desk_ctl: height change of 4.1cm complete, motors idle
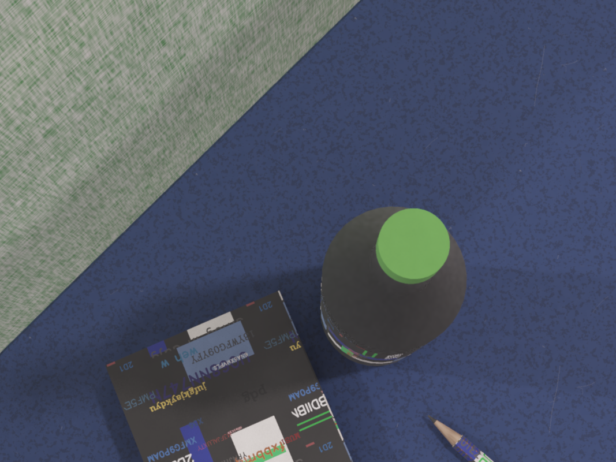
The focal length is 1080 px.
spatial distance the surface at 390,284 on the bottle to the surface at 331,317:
9.9cm
